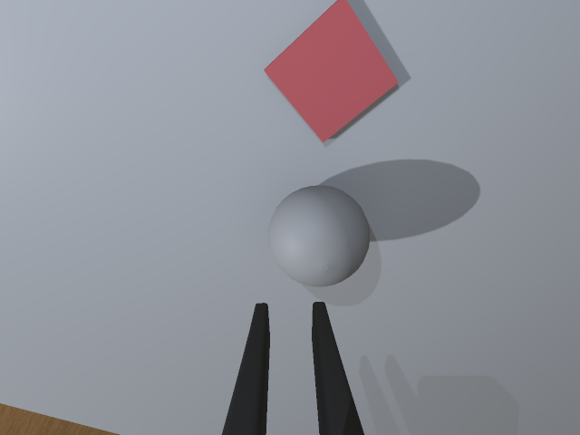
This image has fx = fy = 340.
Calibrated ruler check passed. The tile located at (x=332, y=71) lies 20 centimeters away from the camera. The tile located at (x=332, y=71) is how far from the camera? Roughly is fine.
20 centimeters
